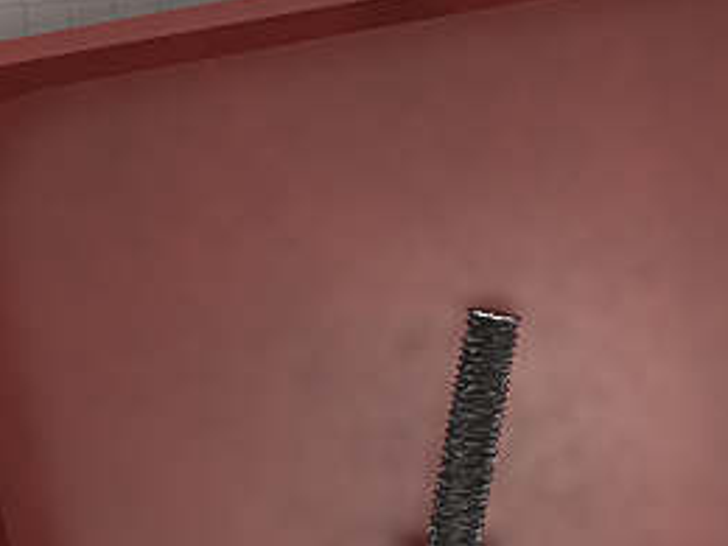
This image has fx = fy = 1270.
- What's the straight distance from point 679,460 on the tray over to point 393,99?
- ~9.9 centimeters
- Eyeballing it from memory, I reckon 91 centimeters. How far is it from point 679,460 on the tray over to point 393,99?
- ~9.9 centimeters
